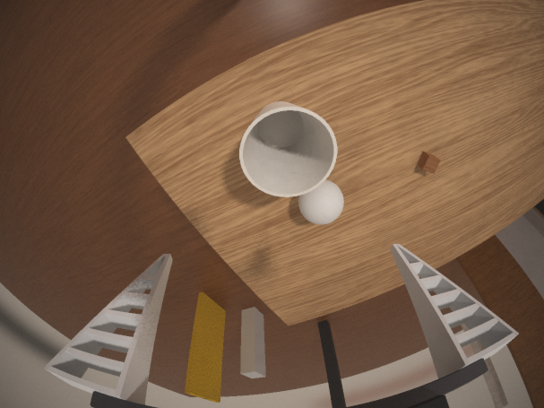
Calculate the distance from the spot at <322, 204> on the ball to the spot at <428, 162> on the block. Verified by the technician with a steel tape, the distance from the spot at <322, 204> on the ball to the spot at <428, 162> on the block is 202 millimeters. 202 millimeters
